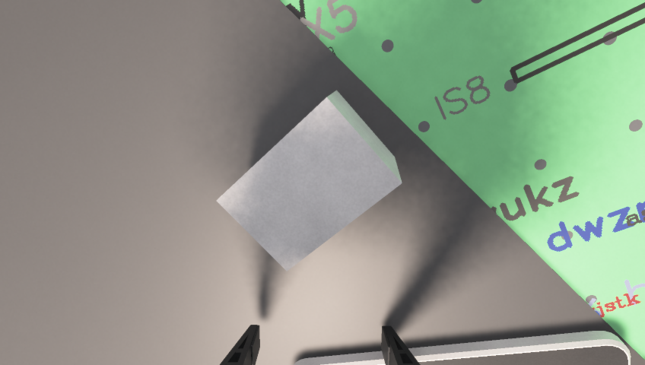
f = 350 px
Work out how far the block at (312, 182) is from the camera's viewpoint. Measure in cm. 11.1 cm
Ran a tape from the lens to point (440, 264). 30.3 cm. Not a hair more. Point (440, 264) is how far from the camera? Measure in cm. 30.3 cm
